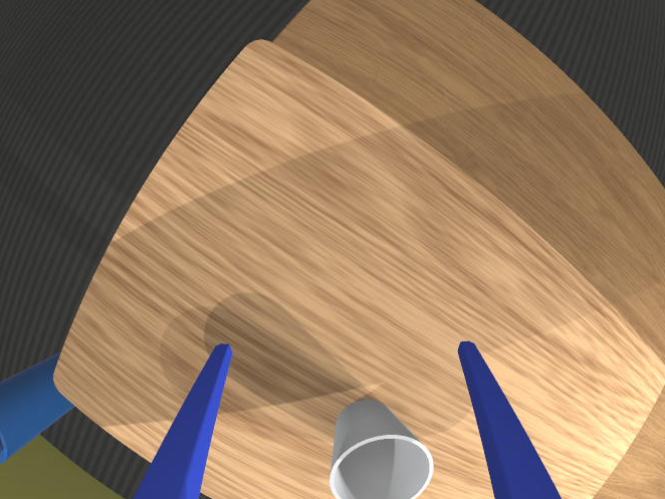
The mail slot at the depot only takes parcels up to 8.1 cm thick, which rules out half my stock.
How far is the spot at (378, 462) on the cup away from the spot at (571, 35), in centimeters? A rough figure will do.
180
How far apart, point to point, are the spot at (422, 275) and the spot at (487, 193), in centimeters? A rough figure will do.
10
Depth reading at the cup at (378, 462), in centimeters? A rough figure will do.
27
